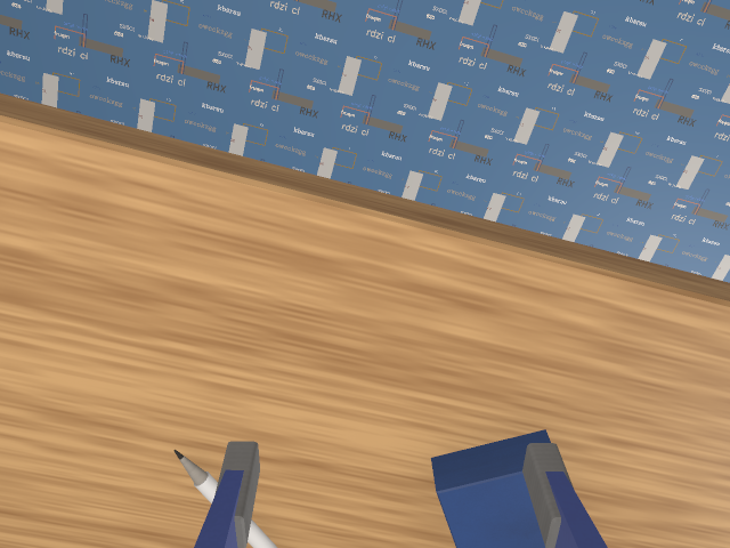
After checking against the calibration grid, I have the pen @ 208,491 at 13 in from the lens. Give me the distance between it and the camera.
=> 13 in.
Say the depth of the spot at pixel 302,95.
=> 41.6 in.
